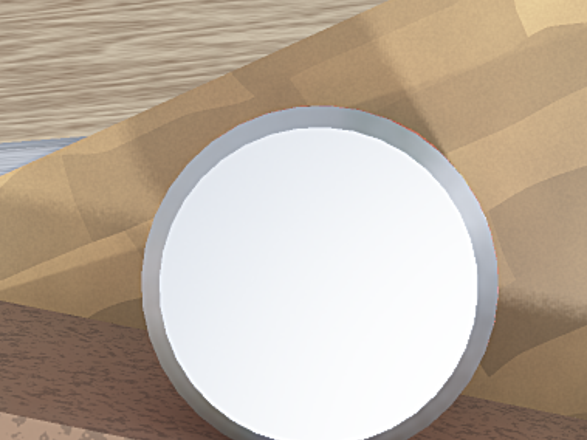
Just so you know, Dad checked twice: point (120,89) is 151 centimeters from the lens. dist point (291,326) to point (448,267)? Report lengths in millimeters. 43mm
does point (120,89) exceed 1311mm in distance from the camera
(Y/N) Y
